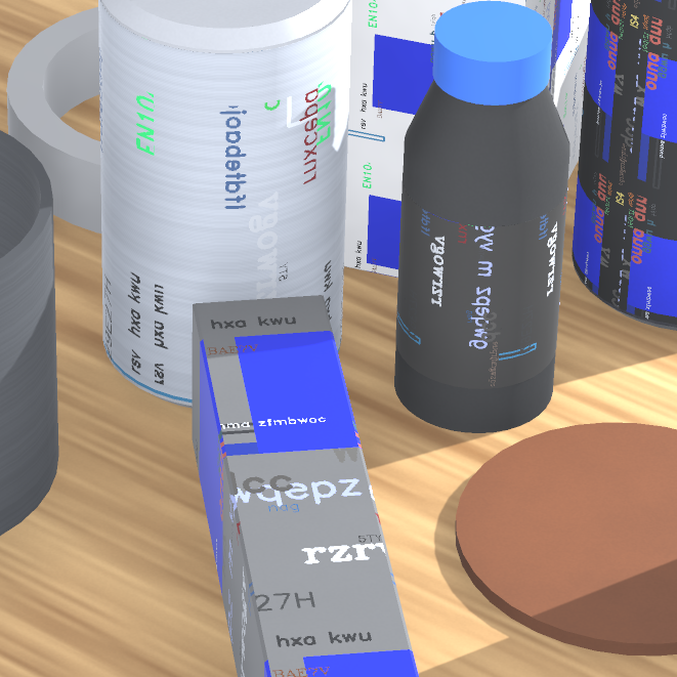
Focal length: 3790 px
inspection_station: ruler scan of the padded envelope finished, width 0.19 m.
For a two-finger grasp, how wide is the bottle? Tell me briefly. The bottle has a width of 0.043 m.
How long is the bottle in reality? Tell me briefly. Along its longest axis, the bottle measures 0.12 m.
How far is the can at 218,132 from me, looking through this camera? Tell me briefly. The can at 218,132 is at a depth of 0.974 m.
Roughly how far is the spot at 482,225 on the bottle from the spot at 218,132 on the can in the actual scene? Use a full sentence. A straight line from the spot at 482,225 on the bottle to the spot at 218,132 on the can would be 0.073 m long.
